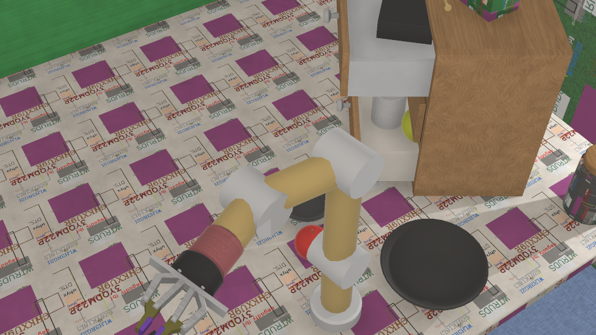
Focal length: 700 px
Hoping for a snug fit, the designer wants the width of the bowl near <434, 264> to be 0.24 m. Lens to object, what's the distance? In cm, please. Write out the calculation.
Real size: about 18.6 cm
Edge pixels: (380, 264), (487, 264)
Apparent size = 487 - 380 = 107 px
Depth = focal length * real size / apparent size = 700 * 18.6 / 107 = 121.7 cm
